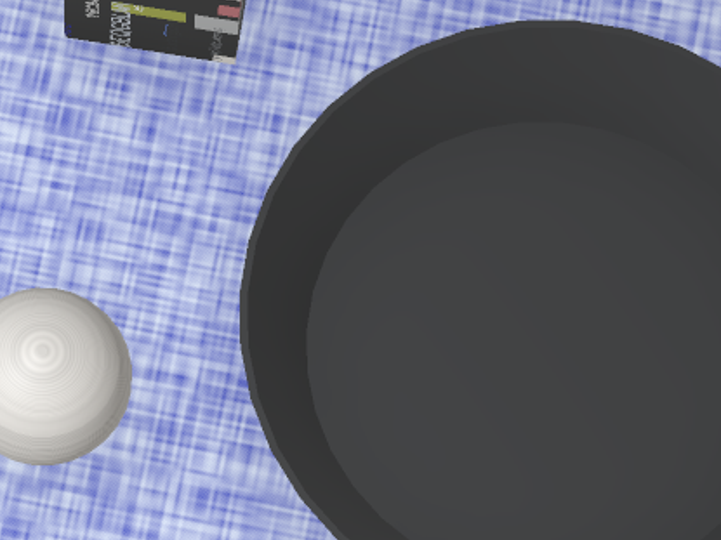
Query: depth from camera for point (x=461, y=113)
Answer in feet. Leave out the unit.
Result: 5.8
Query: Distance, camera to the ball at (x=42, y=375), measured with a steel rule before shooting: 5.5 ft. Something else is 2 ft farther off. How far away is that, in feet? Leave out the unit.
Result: 7.5
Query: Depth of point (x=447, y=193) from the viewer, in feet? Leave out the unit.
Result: 5.8
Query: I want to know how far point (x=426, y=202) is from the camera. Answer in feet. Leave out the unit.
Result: 5.8
